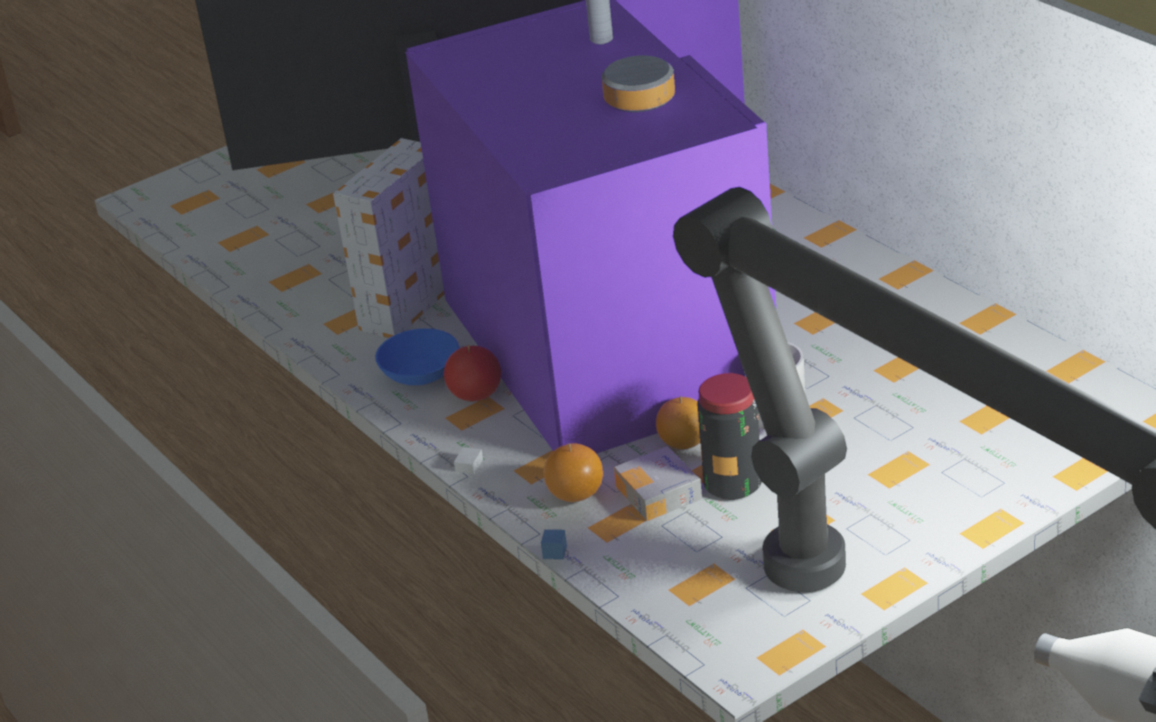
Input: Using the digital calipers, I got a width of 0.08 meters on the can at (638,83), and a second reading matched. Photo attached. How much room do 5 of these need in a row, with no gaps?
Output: 0.4 meters
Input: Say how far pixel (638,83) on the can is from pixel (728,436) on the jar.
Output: 0.41 meters
